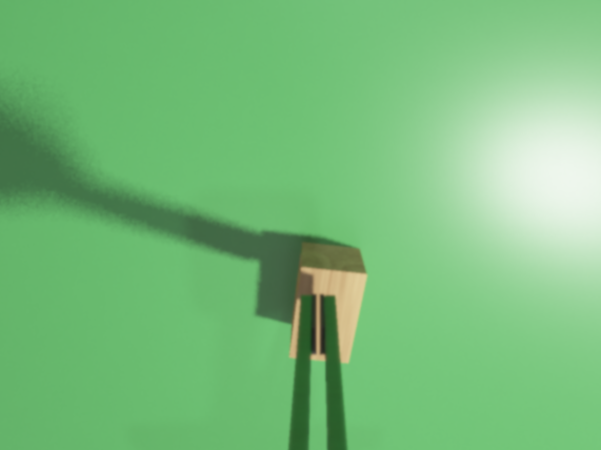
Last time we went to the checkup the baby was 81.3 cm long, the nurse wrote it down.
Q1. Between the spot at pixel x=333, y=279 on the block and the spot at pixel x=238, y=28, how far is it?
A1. The 3D distance between the spot at pixel x=333, y=279 on the block and the spot at pixel x=238, y=28 comes to 7.8 cm.

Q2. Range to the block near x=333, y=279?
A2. Measured from the camera, the block near x=333, y=279 is 11.6 cm away.

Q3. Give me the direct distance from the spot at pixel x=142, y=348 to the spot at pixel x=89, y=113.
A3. The vector from the spot at pixel x=142, y=348 to the spot at pixel x=89, y=113 has a length of 9 cm.

